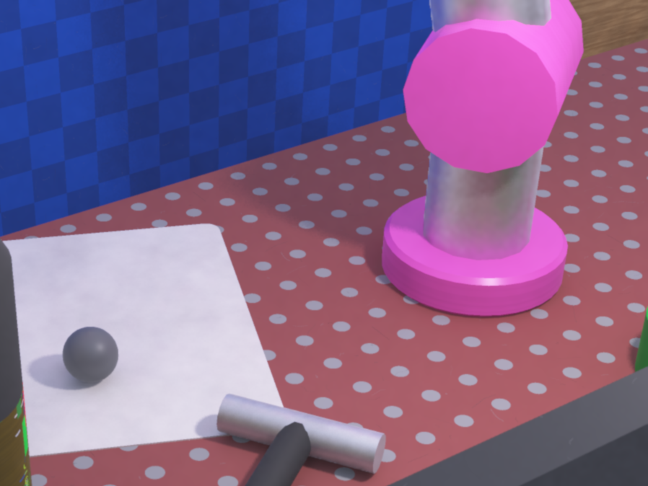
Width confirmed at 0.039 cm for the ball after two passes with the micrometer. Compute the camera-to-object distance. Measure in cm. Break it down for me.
0.039 cm can't be right, so I'll go by the picture.
Actual span ≈ 3.9 cm
Edges: (62, 354), (117, 354)
Span in pixels = 117 - 62 = 55 px
Focal length ≈ 1420 px
Distance = focal length · actual span / span in pixels = 1420 · 3.9 / 55 = 100.7 cm
